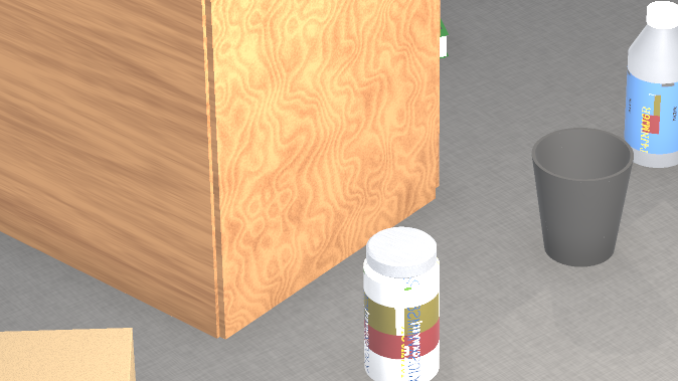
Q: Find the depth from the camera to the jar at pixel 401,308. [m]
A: Measured from the camera, the jar at pixel 401,308 is 2.27 m away.
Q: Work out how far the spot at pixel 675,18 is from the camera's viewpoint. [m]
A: The spot at pixel 675,18 sits 2.54 m from the camera.
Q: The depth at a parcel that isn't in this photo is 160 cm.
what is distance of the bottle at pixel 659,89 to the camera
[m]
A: The depth of the bottle at pixel 659,89 is 2.56 m.
